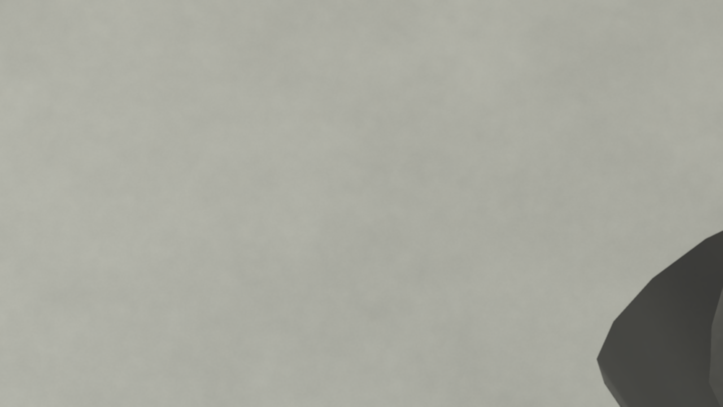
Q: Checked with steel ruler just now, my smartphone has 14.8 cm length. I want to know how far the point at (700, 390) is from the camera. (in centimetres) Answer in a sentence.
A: The depth is 80.1 centimetres.
